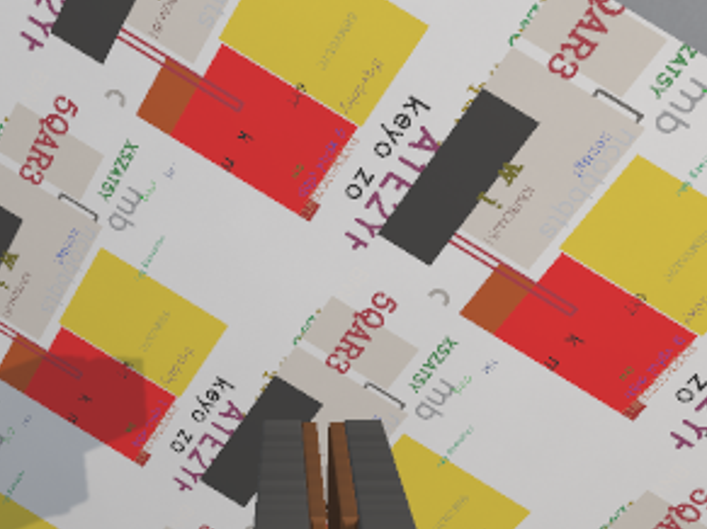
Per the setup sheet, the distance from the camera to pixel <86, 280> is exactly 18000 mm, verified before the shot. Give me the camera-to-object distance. I think there's been a mix-up: it looks like 183 mm, not 18000 mm.
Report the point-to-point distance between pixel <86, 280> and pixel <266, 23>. About 70 mm
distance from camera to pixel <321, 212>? About 171 mm
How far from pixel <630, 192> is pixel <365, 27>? About 57 mm
